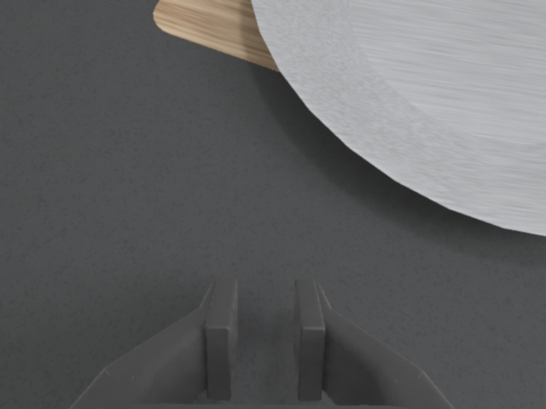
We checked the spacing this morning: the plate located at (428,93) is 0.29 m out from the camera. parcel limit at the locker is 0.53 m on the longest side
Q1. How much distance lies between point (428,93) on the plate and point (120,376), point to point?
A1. 0.247 m.

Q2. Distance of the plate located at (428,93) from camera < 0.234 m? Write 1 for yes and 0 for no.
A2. 0

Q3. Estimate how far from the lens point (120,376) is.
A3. 0.132 m.

